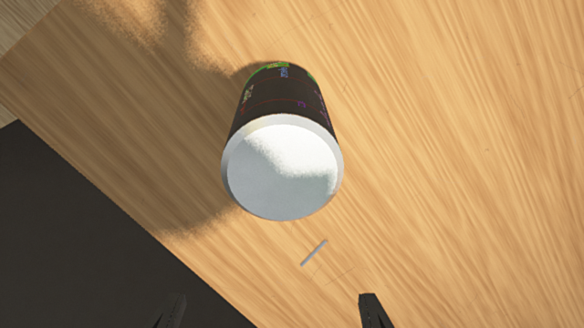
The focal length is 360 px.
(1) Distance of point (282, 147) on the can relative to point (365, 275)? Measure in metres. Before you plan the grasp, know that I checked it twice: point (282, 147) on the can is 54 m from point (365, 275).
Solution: That 54 m doesn't fit this picture. I'd estimate 0.263 m.
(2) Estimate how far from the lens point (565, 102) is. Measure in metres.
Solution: approximately 0.303 m
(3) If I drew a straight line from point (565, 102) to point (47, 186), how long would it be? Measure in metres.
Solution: approximately 0.786 m
